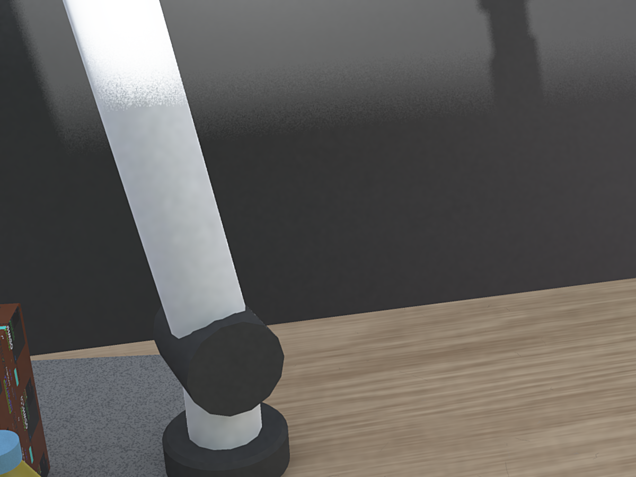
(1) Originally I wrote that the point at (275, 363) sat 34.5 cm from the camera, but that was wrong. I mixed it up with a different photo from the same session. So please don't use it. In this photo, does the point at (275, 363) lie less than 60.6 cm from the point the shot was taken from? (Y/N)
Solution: N.
